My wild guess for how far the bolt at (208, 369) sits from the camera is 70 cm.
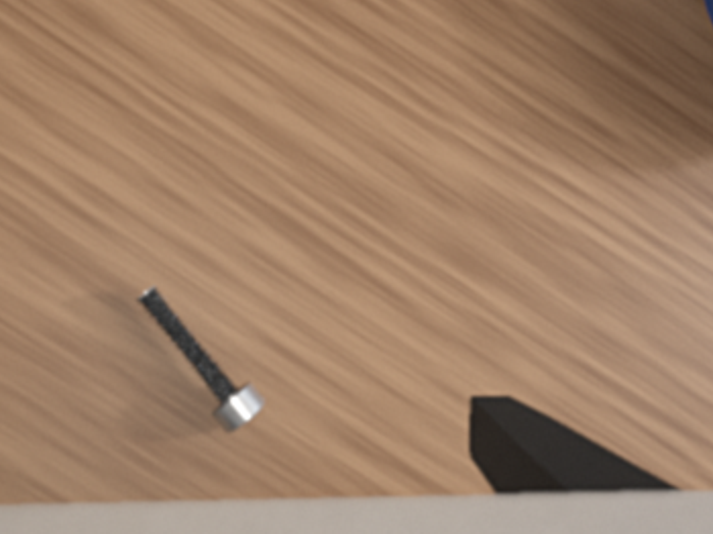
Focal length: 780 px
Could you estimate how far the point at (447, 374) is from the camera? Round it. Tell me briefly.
20 cm.
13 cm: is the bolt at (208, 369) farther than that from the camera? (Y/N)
Y.
